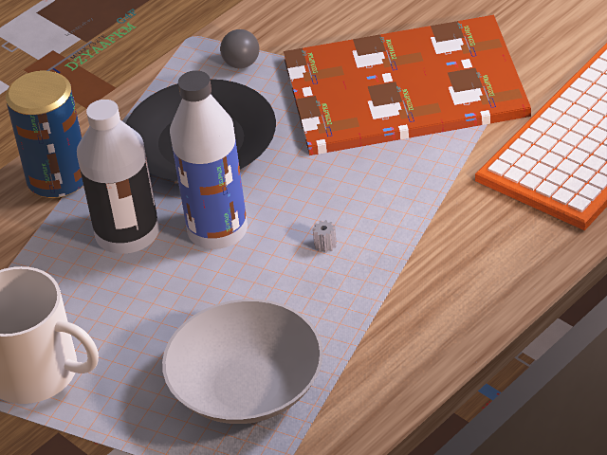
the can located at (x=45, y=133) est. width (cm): 6
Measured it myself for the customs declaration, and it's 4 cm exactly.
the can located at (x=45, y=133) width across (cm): 4
